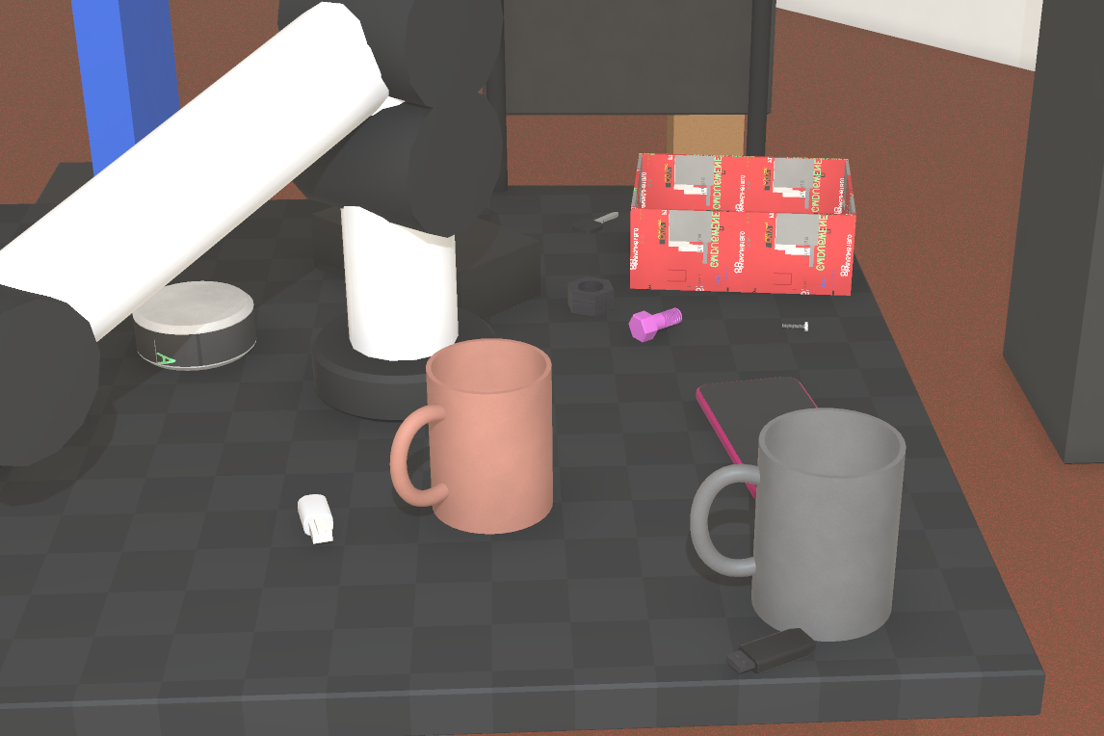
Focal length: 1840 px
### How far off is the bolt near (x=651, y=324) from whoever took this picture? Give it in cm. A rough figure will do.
Its depth is about 134 cm.

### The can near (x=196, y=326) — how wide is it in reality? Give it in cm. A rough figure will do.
Something like 8 cm.

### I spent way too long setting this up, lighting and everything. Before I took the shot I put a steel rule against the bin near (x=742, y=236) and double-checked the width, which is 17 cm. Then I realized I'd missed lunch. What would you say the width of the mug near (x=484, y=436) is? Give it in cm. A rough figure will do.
10 cm

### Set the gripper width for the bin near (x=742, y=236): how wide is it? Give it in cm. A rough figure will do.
17 cm wide.

